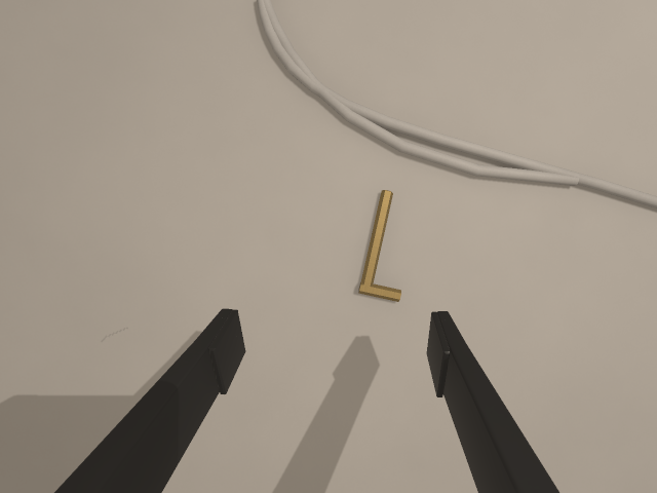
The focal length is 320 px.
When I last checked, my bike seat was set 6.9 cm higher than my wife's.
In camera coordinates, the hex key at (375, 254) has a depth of 15.2 cm.
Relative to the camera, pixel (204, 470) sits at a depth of 15.6 cm.
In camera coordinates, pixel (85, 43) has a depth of 16.5 cm.
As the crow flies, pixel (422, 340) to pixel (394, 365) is 1.8 cm.
